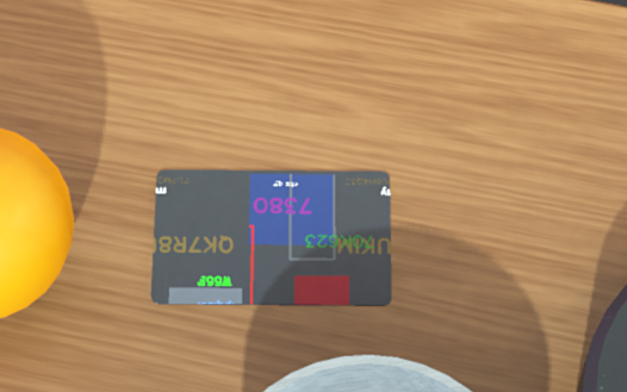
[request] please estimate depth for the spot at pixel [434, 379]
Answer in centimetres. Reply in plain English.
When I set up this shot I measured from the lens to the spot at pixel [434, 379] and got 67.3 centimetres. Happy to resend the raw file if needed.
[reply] 67.3 centimetres from the camera.
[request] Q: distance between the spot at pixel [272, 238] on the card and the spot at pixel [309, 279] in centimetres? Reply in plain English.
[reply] I get 2.1 centimetres.
